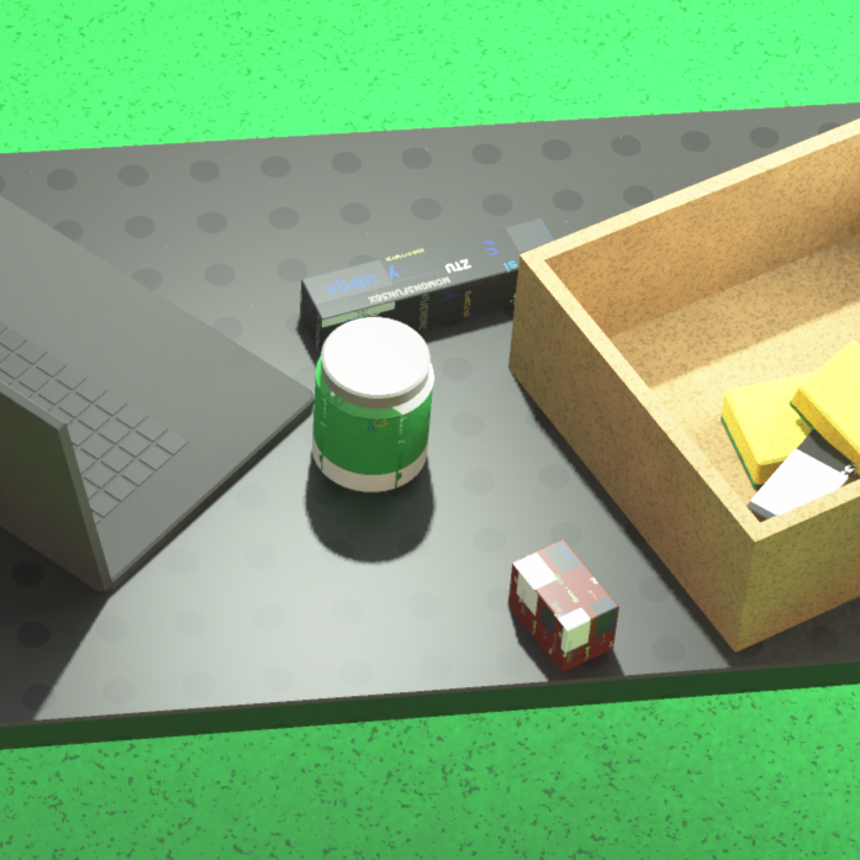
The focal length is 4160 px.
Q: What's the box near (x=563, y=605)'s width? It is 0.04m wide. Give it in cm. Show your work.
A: Physical size = 4.0 cm (from the question)
So the width is 4.0 cm.
